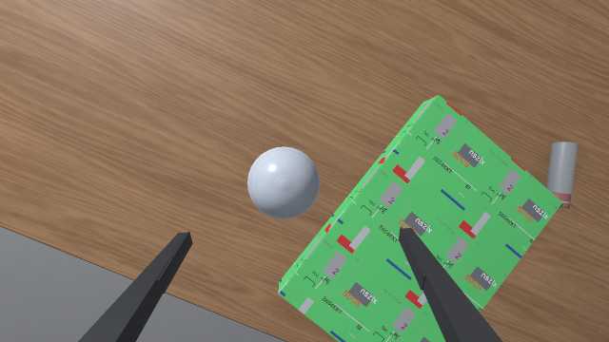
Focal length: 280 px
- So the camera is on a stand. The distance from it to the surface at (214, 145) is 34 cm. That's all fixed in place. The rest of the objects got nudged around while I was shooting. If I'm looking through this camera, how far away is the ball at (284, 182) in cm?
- The depth is 26.7 centimeters.
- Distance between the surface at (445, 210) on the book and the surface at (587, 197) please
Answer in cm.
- Straight line: 22.3 centimeters.
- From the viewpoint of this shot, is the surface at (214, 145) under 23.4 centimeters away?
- No.
